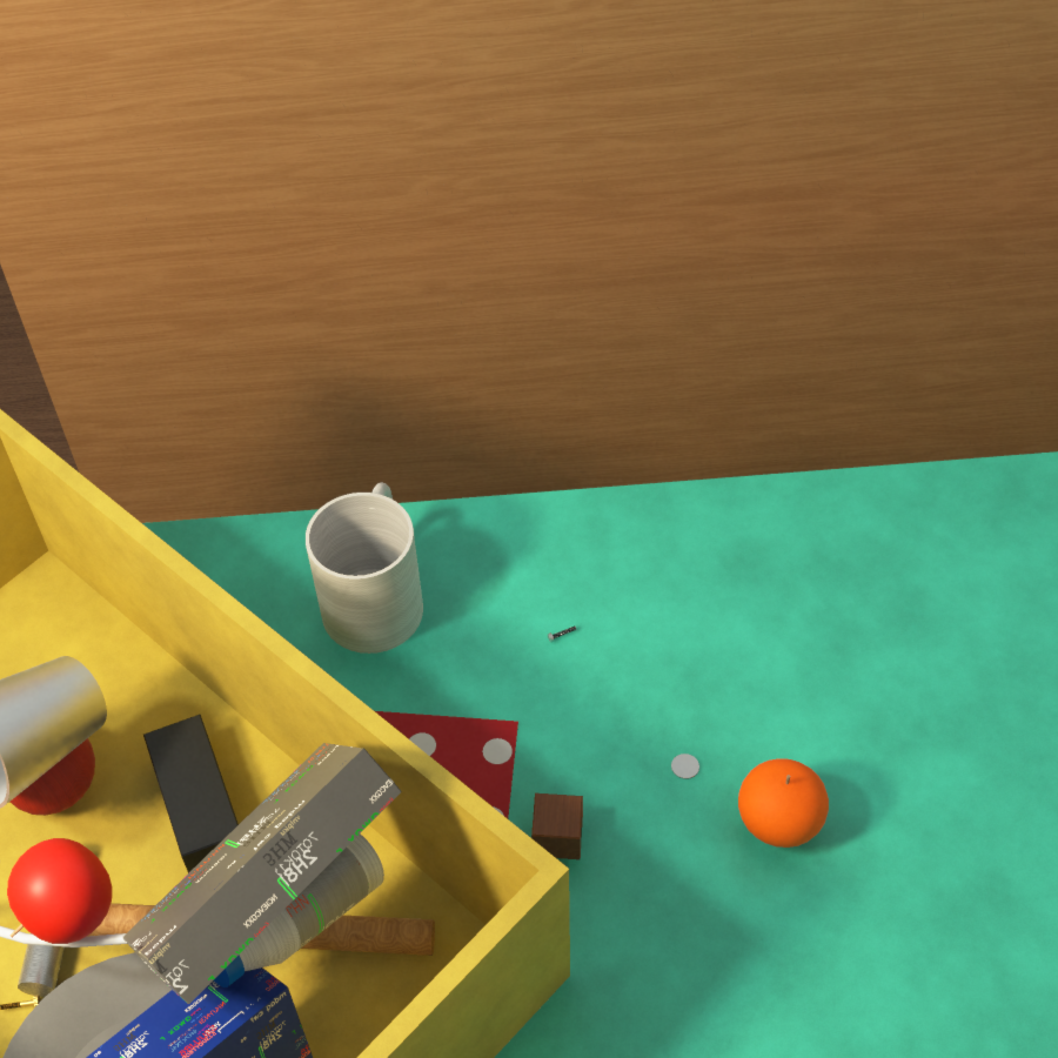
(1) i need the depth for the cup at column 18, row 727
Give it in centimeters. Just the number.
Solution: 115.2
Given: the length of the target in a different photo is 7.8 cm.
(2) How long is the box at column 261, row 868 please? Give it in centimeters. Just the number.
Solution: 18.6
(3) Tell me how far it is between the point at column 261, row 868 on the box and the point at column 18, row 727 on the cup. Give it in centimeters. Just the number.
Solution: 23.4
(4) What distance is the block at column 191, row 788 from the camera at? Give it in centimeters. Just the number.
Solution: 124.8
